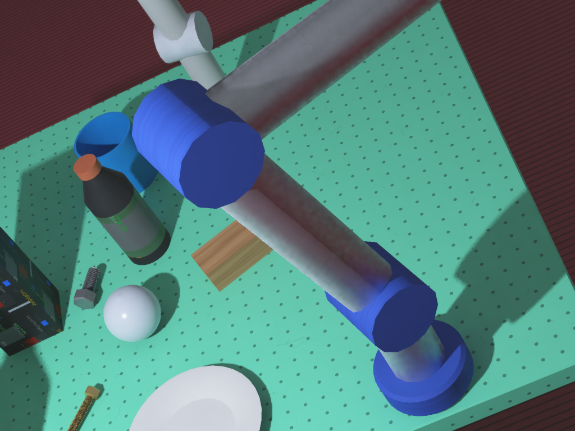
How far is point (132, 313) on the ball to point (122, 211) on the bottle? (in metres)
0.13
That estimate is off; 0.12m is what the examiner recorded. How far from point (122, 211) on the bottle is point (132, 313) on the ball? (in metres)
0.12
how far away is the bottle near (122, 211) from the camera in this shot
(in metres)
1.38
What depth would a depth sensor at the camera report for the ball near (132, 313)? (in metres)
1.33
